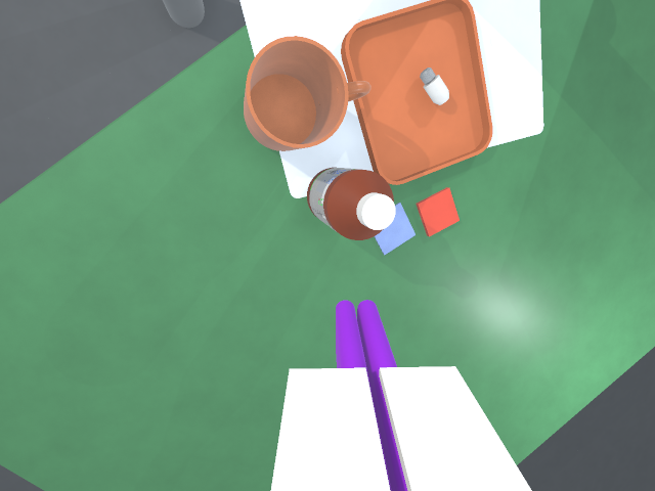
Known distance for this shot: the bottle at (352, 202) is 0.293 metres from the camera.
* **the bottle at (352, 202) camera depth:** 0.293 metres
